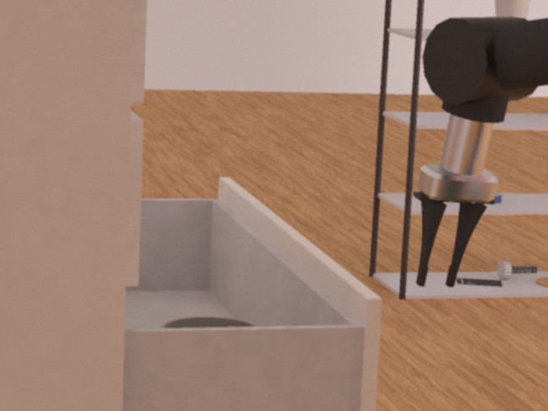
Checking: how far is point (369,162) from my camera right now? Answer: roughly 464cm
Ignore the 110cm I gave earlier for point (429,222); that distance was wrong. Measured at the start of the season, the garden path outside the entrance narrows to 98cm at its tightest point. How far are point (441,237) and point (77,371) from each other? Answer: roughly 246cm
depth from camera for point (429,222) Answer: roughly 215cm
